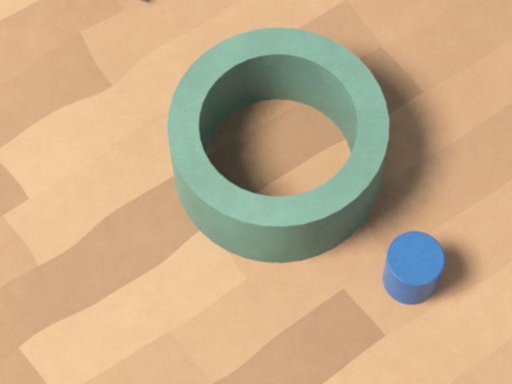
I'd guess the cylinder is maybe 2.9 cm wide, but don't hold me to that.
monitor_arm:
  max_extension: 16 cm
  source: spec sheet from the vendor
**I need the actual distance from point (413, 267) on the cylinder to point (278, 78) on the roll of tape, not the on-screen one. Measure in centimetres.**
12.2

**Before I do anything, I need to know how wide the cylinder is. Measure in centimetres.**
2.7

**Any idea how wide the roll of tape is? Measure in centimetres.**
10.3

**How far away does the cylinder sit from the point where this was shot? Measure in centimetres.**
63.9

